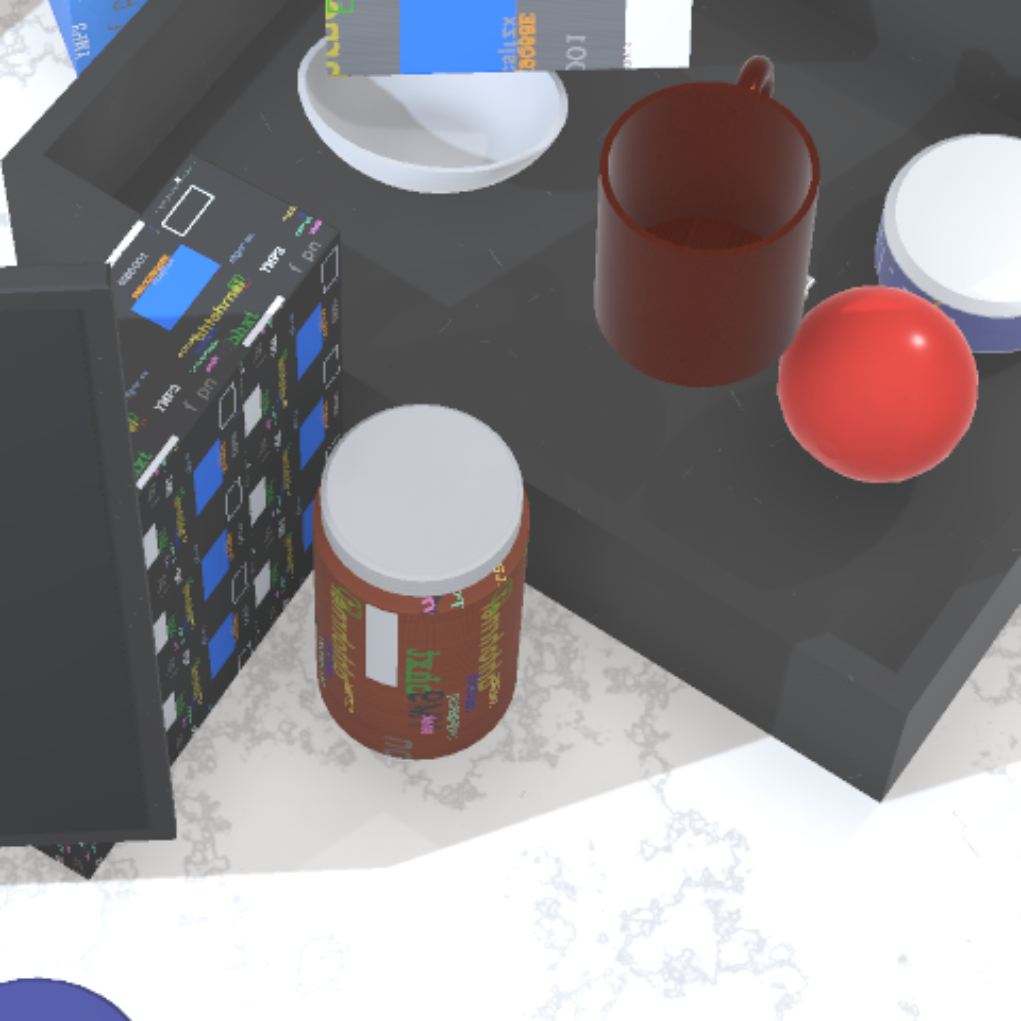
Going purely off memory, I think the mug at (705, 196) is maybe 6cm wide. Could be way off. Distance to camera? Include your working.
Actual span ~ 7.7 cm
Endpoints: (597, 215), (814, 225)
Span in pixels = sqrt((814 - 597)**2 + (225 - 215)**2) = 217 px
Focal length ~ 3520 px
Distance = focal length * actual span / span in pixels = 3520 * 7.7 / 217 = 124.9 cm
